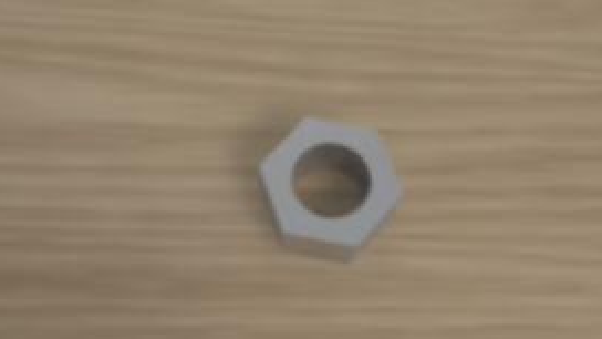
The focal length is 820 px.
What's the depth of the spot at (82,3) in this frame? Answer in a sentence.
The spot at (82,3) sits about 29.3 centimetres away.
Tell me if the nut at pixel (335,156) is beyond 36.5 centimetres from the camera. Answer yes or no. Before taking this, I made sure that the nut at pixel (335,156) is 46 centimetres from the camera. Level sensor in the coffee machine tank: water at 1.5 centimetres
yes
